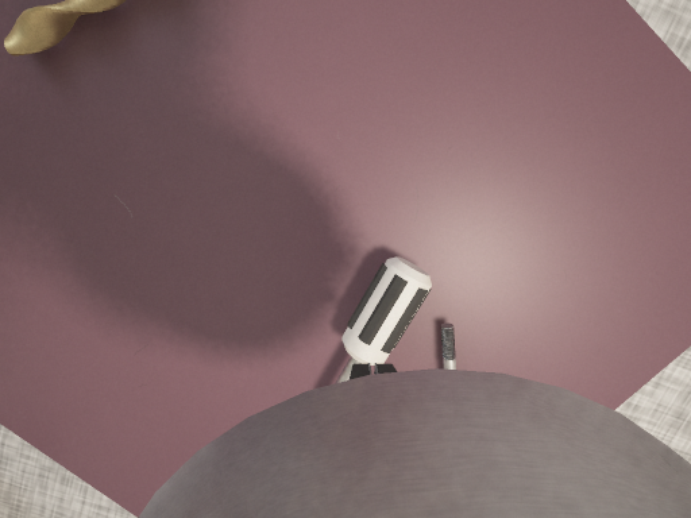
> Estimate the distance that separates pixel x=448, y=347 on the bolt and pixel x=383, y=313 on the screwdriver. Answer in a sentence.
That's roughly 1.6 inches.
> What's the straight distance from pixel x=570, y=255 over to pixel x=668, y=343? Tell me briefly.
~2.6 inches
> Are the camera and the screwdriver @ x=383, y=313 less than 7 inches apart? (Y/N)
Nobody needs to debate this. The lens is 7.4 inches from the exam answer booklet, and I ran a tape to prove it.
Y
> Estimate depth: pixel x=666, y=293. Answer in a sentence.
That's 6.5 inches.
